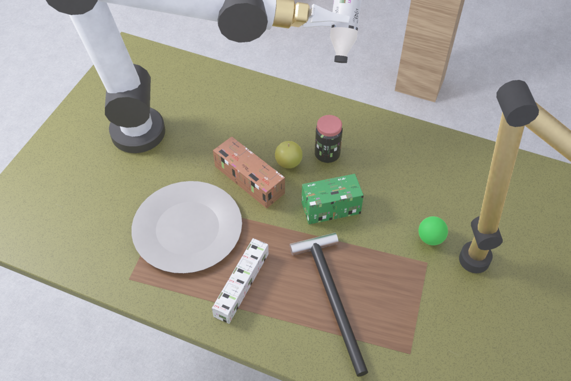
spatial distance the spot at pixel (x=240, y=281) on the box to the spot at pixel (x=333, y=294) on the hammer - 20 centimeters
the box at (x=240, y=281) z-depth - 145 centimeters
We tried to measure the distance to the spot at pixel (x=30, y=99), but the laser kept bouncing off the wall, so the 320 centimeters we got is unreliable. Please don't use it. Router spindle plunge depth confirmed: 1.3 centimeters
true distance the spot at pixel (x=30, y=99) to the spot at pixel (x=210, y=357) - 151 centimeters
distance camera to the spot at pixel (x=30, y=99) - 302 centimeters
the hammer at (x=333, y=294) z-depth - 145 centimeters
